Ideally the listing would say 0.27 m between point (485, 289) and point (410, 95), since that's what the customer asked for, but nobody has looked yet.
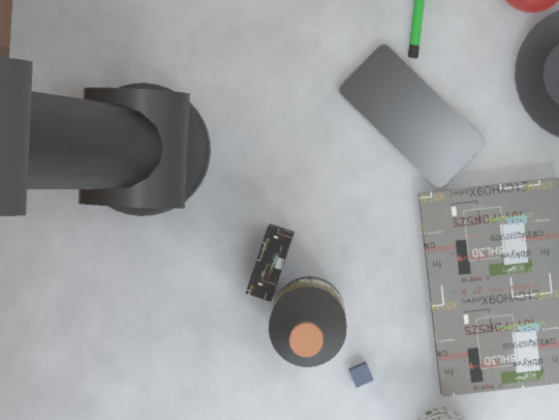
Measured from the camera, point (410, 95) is 1.73 m away.
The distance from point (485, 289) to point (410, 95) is 0.22 m.
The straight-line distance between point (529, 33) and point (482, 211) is 0.2 m.
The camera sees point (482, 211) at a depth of 1.71 m.
